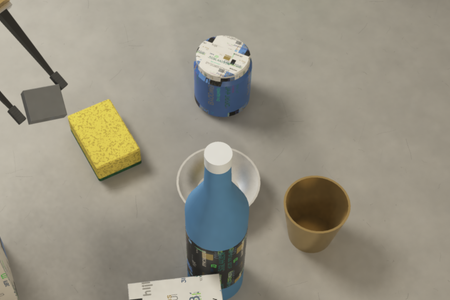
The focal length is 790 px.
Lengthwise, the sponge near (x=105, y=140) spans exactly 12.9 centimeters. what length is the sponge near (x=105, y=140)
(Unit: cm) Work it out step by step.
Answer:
Physical size ≈ 12.9 cm (given)
So the length is 12.9 cm.
